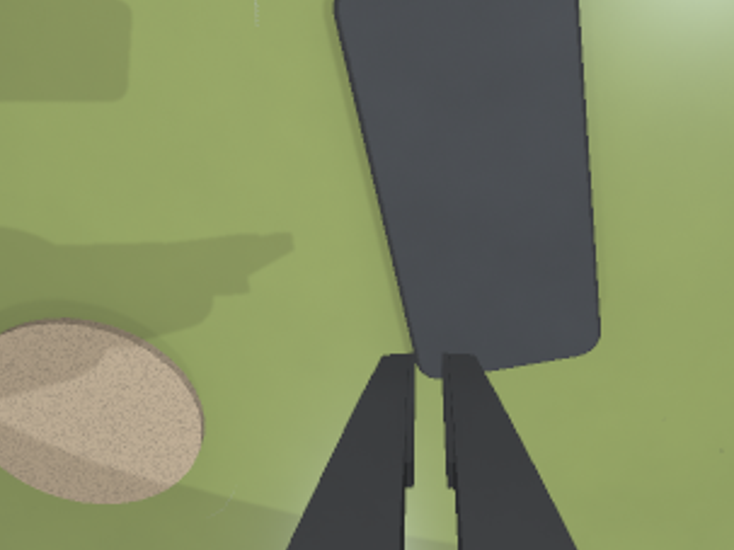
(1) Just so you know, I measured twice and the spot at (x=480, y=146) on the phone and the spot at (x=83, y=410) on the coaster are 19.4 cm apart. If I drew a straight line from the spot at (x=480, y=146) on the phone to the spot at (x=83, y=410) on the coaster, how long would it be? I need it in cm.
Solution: It comes to 19.4 cm.
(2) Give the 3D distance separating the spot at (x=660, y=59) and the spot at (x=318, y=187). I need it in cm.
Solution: Straight line: 12.2 cm.
